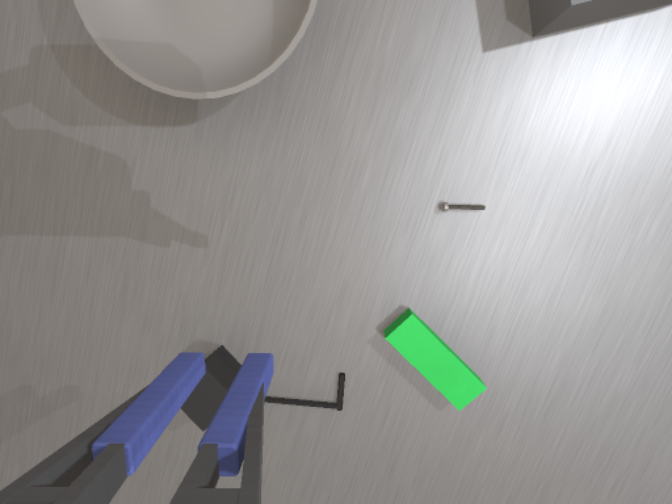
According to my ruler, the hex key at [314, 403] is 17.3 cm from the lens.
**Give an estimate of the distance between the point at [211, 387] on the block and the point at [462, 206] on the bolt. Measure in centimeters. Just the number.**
13.1

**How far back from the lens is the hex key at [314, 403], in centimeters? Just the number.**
17.3

